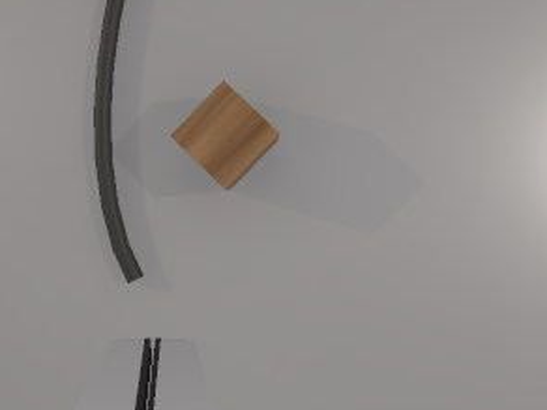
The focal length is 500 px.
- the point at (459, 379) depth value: 200 mm
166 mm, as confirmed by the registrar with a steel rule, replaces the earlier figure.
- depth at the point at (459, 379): 166 mm
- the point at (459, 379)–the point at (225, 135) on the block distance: 102 mm
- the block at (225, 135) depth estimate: 140 mm
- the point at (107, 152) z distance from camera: 156 mm
